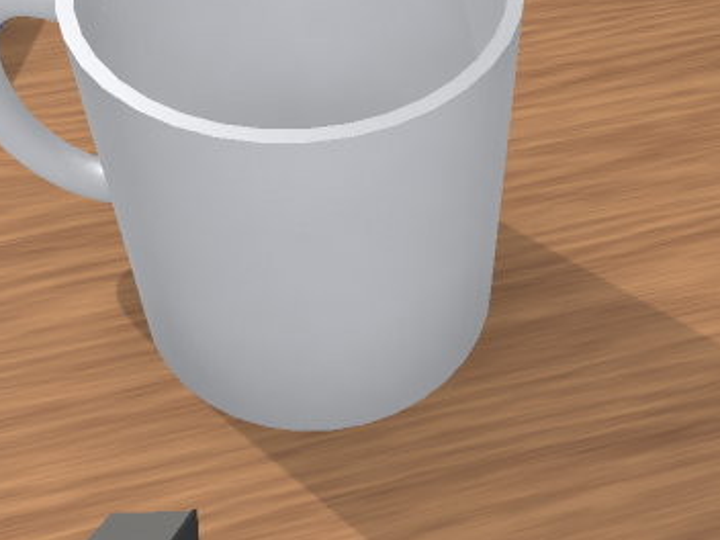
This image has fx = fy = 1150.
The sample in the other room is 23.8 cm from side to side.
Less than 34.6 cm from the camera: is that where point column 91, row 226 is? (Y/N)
Y.
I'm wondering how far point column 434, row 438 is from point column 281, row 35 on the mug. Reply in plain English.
They're about 10 cm apart.
